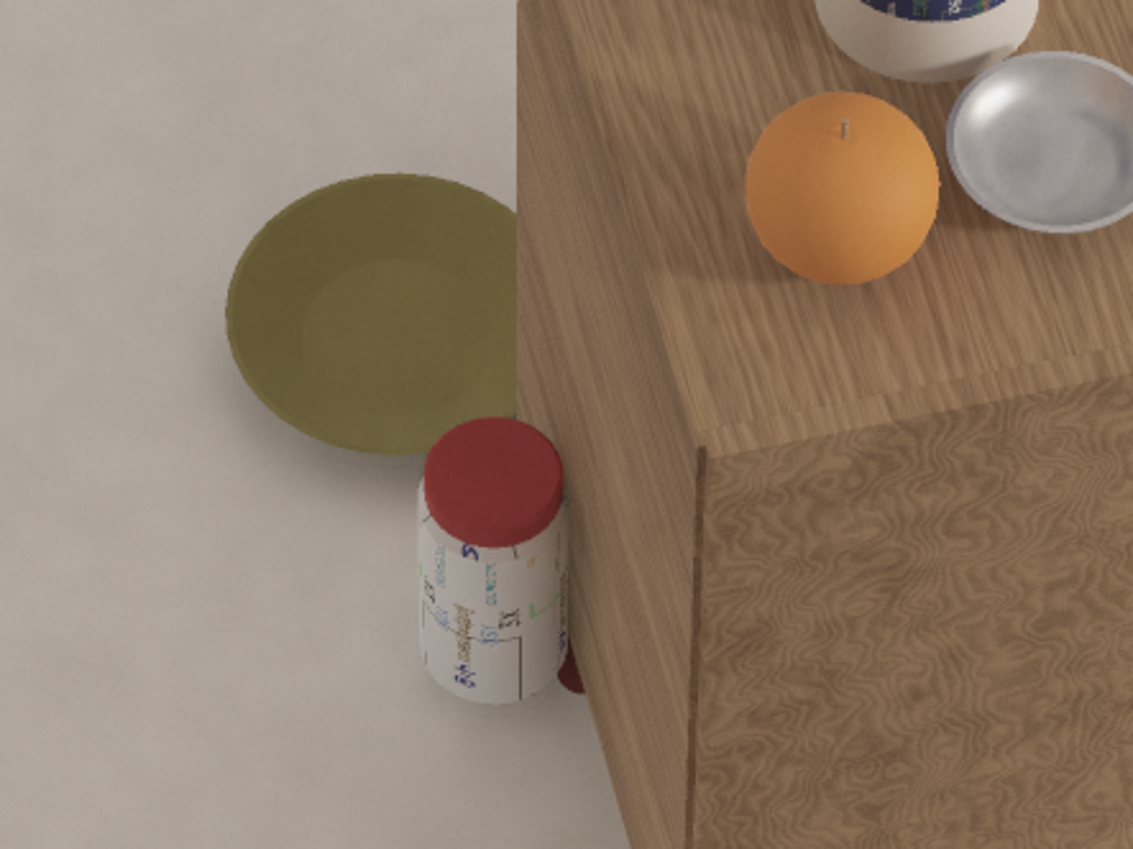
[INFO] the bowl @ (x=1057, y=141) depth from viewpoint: 349 cm.
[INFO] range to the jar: 375 cm.
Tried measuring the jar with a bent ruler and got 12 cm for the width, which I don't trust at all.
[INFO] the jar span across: 6 cm.
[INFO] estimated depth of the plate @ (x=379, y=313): 396 cm.
